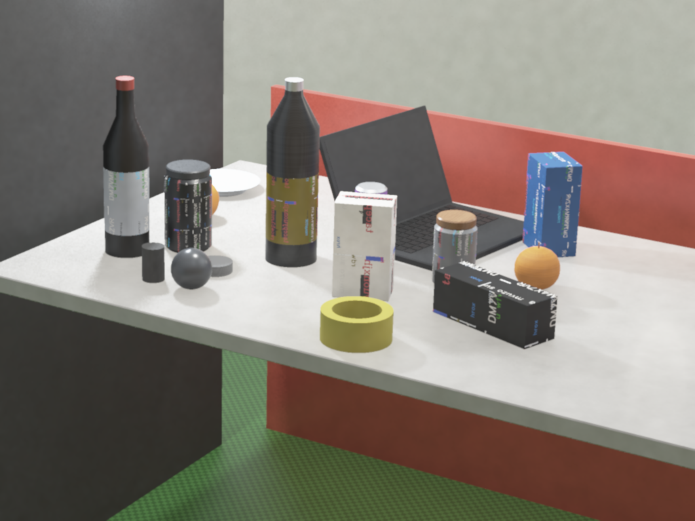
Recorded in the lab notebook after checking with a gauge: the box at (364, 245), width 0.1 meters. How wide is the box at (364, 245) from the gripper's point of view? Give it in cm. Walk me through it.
Real span = 10.0 cm (your figure)
There's nothing to calculate: the width is 10.0 cm.
